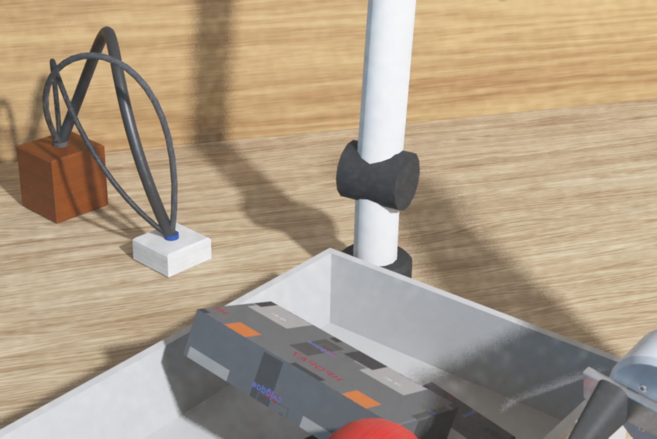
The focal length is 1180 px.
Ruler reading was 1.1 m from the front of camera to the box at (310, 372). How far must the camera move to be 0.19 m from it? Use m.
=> 0.91 m
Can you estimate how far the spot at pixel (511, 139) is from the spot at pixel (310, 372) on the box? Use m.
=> 1.038 m
